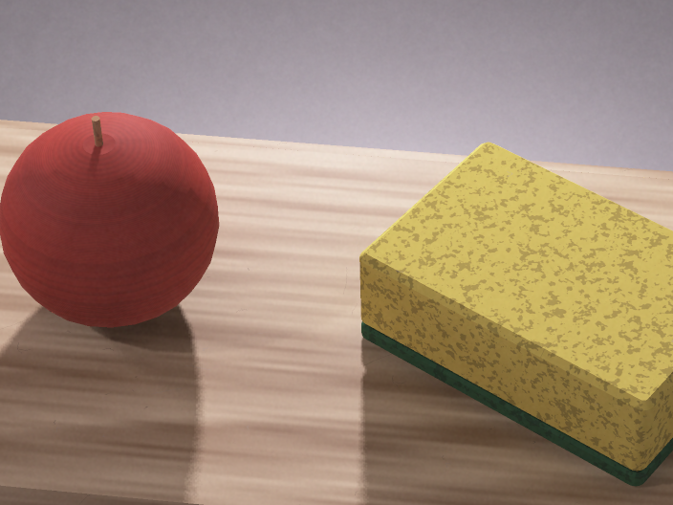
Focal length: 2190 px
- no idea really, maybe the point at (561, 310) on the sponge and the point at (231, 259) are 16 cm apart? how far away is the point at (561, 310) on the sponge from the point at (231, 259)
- 12.4 cm
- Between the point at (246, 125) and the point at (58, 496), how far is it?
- 78.4 cm
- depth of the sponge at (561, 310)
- 64.4 cm
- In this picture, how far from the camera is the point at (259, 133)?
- 141.1 cm
